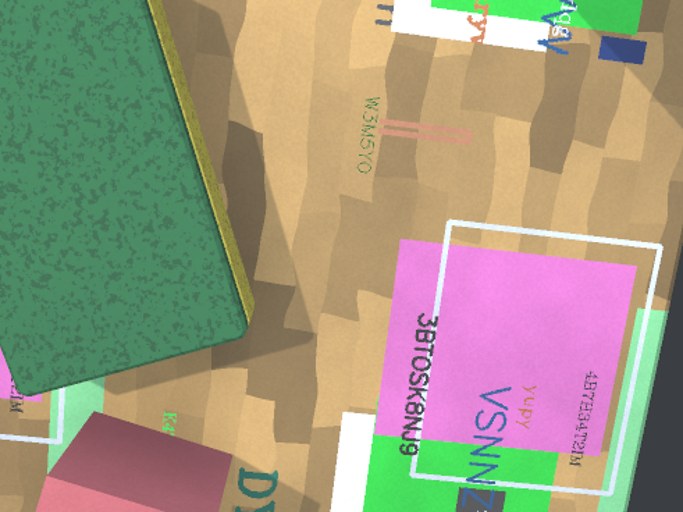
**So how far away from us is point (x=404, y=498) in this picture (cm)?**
24.5

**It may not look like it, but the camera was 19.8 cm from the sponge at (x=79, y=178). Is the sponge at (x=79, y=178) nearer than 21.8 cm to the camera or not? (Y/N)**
Y

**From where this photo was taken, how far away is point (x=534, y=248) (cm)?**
23.1

